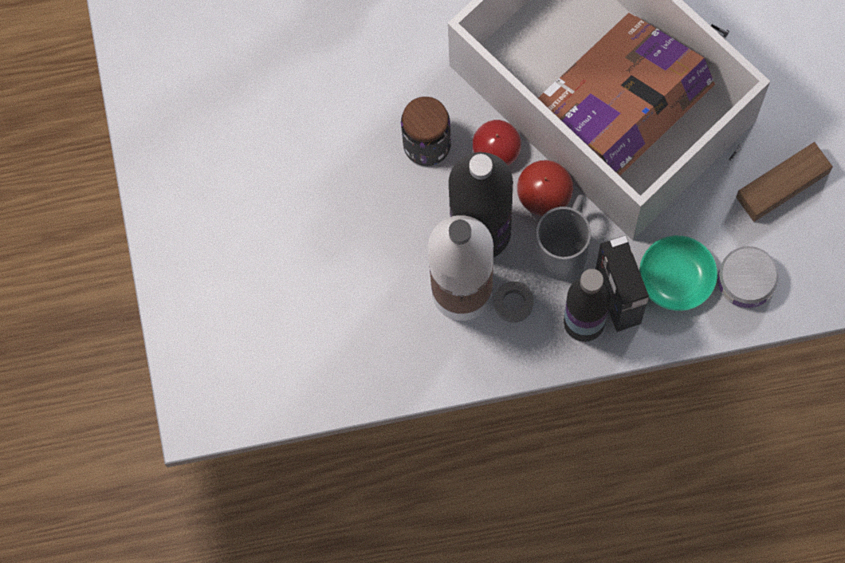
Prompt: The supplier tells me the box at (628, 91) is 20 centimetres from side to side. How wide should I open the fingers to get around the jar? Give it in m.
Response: Roughly 0.07 meters

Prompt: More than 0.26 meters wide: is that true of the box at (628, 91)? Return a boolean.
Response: False

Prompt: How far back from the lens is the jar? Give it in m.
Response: Roughly 3.12 meters

